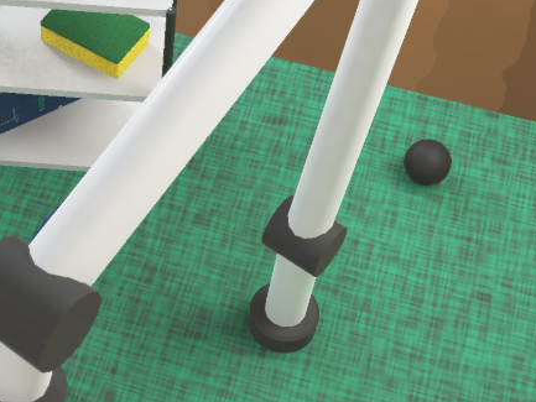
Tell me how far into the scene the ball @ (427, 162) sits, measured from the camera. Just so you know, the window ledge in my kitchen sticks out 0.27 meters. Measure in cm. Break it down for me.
True span ≈ 5.5 cm
Endpoints: (404, 162), (451, 162)
Span in pixels = 451 − 404 = 47 px
Focal length ≈ 1250 px
Distance = focal length × true span / span in pixels = 1250 × 5.5 / 47 = 146.3 cm
